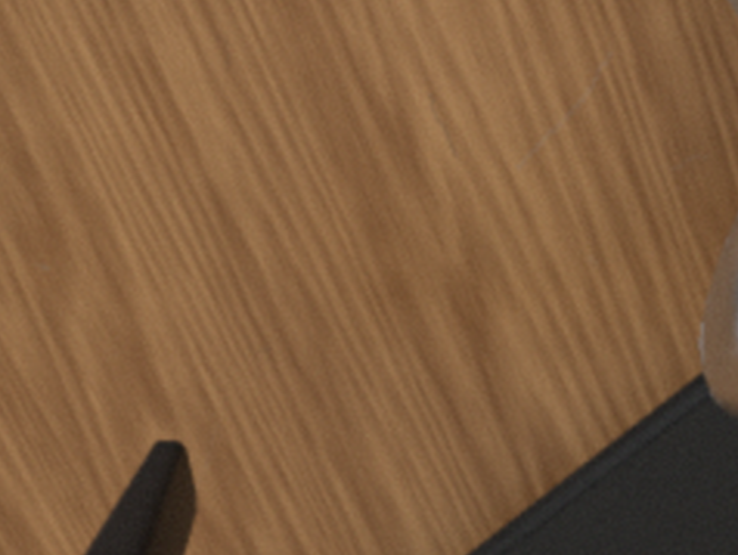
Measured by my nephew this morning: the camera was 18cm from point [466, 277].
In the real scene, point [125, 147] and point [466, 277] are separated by 6.1cm, point to point.
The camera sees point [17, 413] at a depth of 20.7cm.
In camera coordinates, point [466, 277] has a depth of 18cm.
